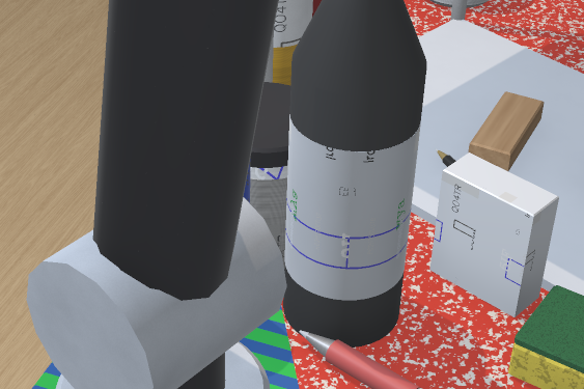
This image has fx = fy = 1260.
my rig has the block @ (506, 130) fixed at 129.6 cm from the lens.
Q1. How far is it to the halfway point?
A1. 64.8 cm

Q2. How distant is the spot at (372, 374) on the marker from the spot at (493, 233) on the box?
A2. 16.9 cm

